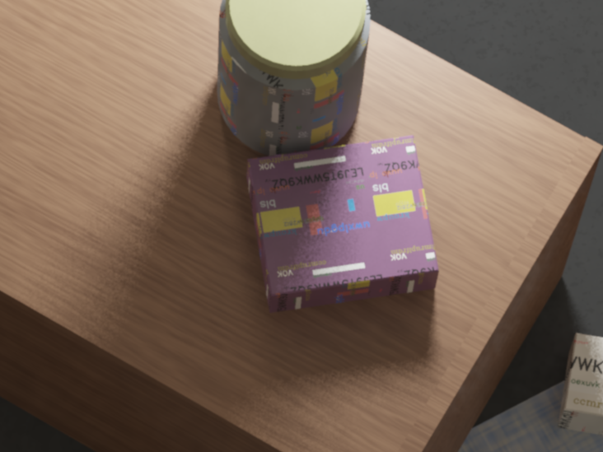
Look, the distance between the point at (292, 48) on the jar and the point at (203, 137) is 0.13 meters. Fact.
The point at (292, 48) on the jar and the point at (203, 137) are 0.13 meters apart.
